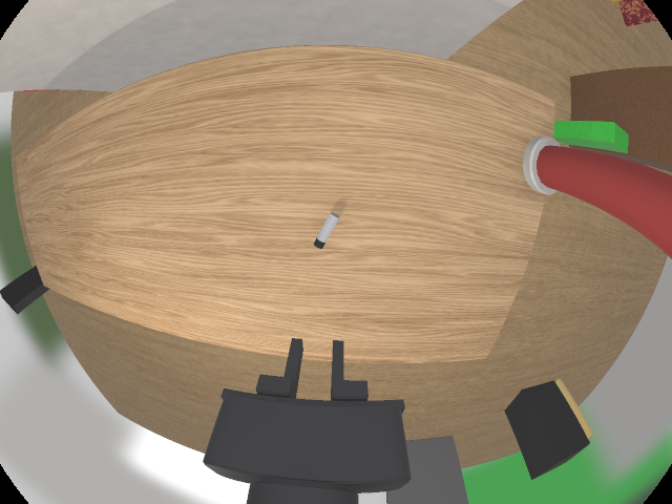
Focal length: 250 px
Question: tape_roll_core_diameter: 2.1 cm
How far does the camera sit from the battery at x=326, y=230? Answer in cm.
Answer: 32.3 centimeters

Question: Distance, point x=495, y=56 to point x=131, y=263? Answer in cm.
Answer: 165.5 centimeters

